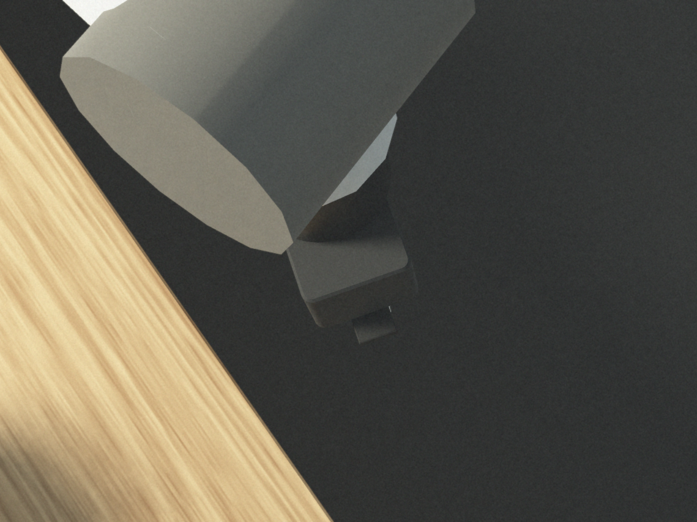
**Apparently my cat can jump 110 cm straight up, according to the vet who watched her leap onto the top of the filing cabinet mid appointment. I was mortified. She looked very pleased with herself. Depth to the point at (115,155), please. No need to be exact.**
Maybe 188 cm.

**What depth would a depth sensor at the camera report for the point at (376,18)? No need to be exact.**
The depth is 51 cm.

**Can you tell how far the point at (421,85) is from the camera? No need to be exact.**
The point at (421,85) sits about 194 cm away.

